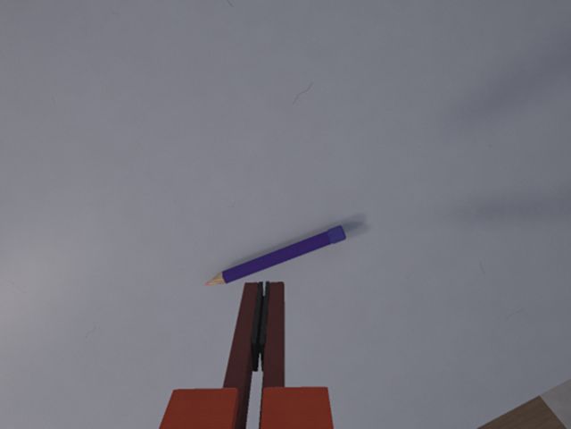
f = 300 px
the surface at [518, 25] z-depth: 143 mm
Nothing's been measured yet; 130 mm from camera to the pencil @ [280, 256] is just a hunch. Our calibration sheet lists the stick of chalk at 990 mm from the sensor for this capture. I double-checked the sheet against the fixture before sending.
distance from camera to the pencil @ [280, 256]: 183 mm
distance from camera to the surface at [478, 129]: 163 mm
